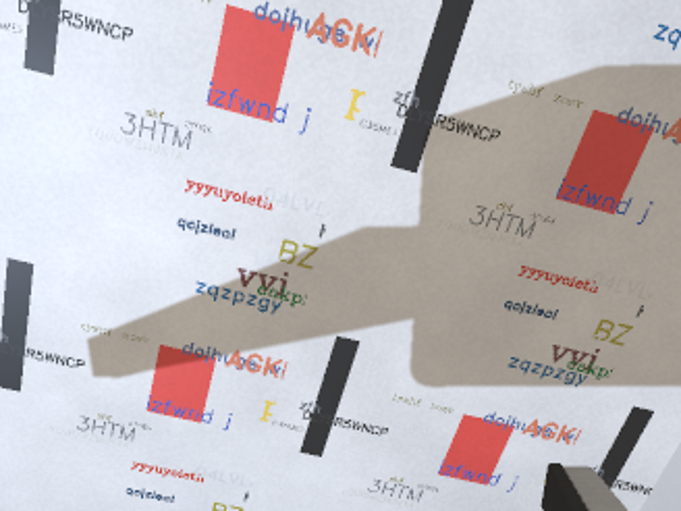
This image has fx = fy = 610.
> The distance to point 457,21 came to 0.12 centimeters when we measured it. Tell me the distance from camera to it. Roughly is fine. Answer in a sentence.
About 11 centimeters, going by the photo. Is 0.12 centimeters a typo?
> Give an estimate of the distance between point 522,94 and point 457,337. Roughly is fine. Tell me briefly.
Roughly 5 centimeters in a straight line.
